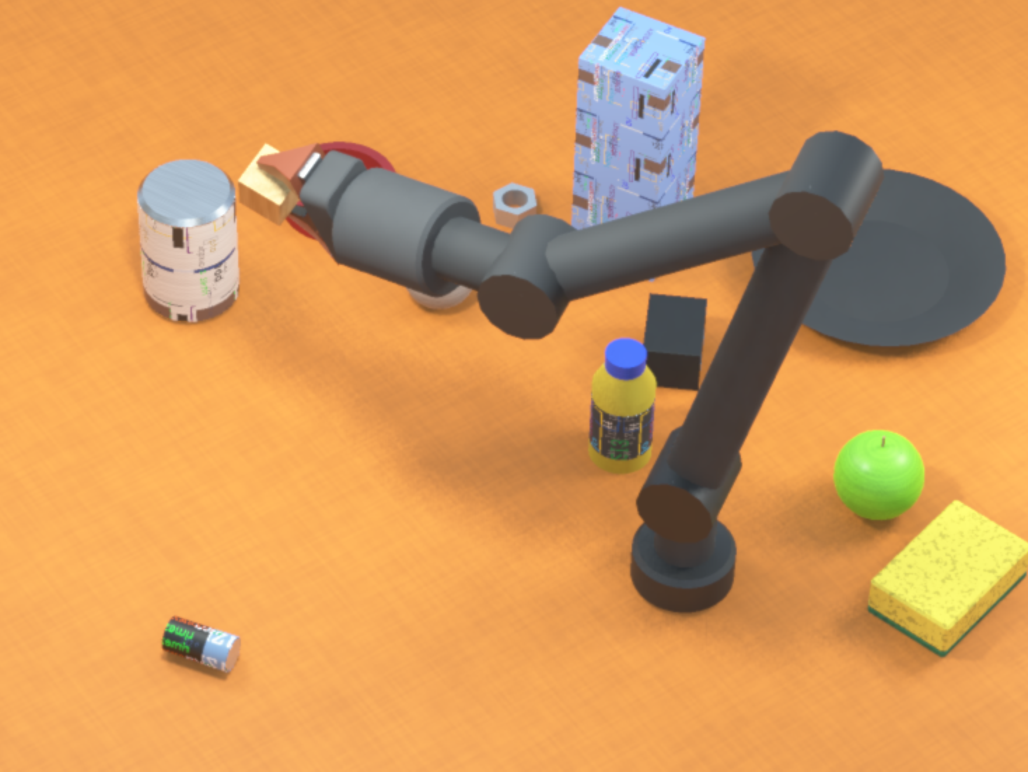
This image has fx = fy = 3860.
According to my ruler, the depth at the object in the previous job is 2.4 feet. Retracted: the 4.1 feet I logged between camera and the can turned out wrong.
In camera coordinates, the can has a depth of 9.5 feet.
